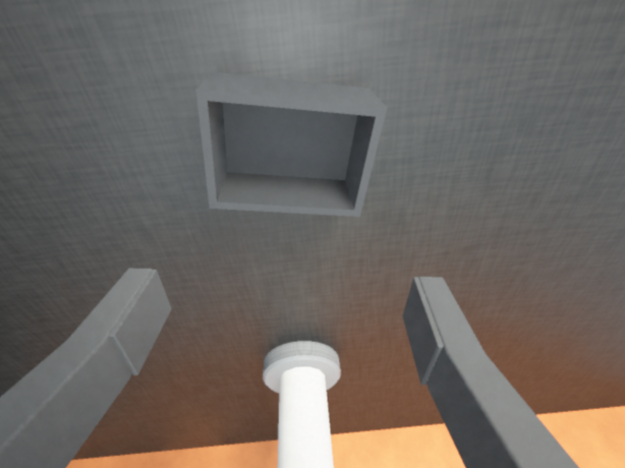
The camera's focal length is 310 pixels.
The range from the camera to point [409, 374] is 400 millimeters.
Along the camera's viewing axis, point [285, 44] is 167 millimeters out.
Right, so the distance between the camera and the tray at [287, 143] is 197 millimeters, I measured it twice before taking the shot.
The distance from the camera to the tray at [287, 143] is 197 millimeters.
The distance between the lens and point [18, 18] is 152 millimeters.
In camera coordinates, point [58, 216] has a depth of 221 millimeters.
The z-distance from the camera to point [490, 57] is 177 millimeters.
